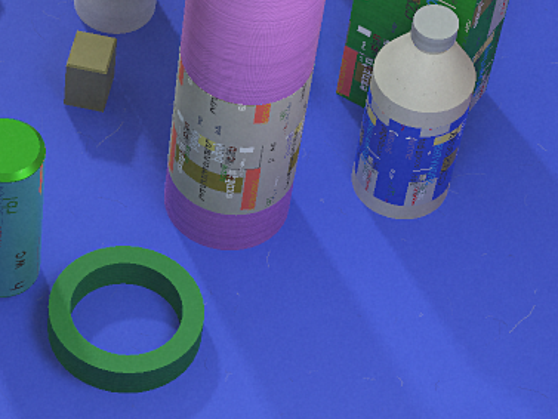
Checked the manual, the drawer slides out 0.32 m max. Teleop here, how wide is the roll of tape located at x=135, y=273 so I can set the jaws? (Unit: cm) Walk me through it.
Distance from the camera ≈ 182.3 cm
Edges: (48, 319), (203, 319)
Apparent size = 203 − 48 = 155 px
Focal length ≈ 2720 px
True size = distance from the camera × apparent size / focal length = 182.3 × 155 / 2720 = 10.4 cm
